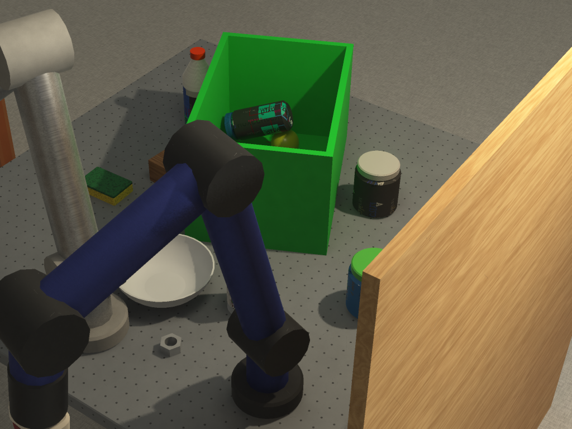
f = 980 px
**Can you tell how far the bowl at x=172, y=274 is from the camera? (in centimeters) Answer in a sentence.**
The camera is separated from the bowl at x=172, y=274 by 171.8 centimetres.

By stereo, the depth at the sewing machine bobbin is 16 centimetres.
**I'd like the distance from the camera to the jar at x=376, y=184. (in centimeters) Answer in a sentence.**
The jar at x=376, y=184 has a depth from the camera of 180 centimetres.

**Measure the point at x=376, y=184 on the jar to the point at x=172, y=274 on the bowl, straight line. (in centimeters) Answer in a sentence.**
From the point at x=376, y=184 on the jar to the point at x=172, y=274 on the bowl it is 40.7 centimetres.

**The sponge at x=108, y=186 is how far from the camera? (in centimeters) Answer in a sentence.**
The z-distance from the camera to the sponge at x=108, y=186 is 187.3 centimetres.

